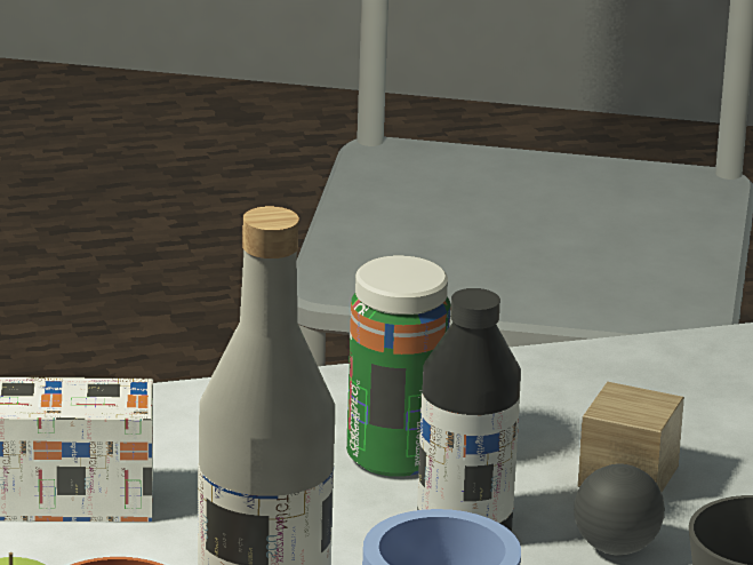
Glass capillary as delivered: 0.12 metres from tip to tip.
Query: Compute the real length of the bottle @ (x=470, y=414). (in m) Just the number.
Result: 0.14
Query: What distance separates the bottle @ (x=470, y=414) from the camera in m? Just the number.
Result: 2.17
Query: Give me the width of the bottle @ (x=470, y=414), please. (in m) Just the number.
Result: 0.06
